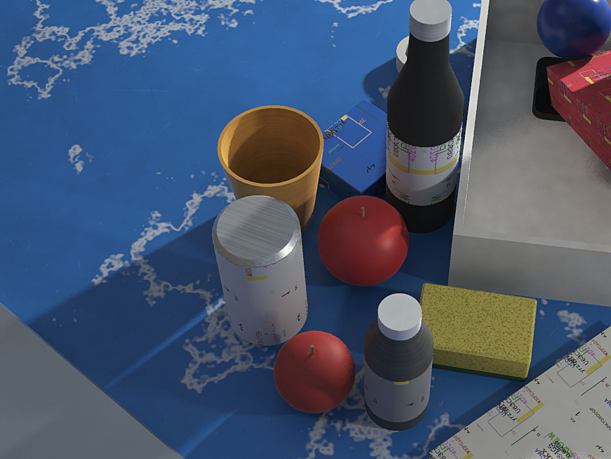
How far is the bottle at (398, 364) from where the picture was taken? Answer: Approx. 0.756 meters.
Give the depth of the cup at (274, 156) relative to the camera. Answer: Approx. 0.952 meters.
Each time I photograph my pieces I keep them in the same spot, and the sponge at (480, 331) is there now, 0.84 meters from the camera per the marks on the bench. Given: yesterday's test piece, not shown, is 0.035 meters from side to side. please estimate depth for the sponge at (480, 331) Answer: 0.84 meters.
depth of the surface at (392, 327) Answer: Approx. 0.731 meters.
